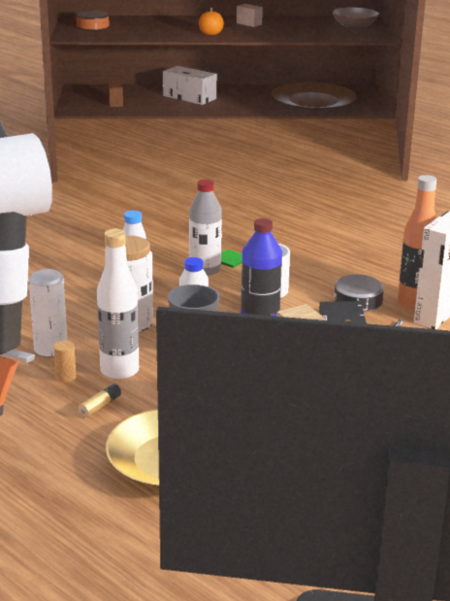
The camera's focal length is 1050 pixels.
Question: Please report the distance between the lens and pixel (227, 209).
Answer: approx. 218.9 cm

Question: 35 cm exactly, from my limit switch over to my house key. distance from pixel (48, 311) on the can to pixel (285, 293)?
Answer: approx. 45 cm

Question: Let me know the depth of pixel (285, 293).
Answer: approx. 185.4 cm

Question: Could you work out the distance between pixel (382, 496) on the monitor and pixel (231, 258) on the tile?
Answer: approx. 98.9 cm

